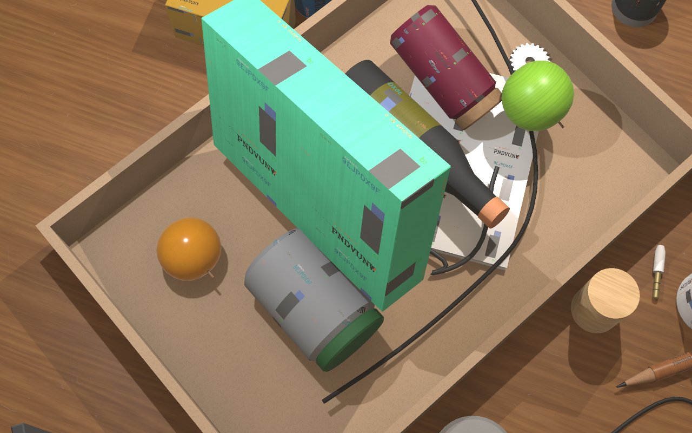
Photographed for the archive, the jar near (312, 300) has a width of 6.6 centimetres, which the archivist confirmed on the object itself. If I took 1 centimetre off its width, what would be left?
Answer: Going by the figure you gave, it's 5.6 centimetres.
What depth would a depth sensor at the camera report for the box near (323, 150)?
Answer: 65.7 centimetres.
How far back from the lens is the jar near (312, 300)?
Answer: 73.9 centimetres from the camera.
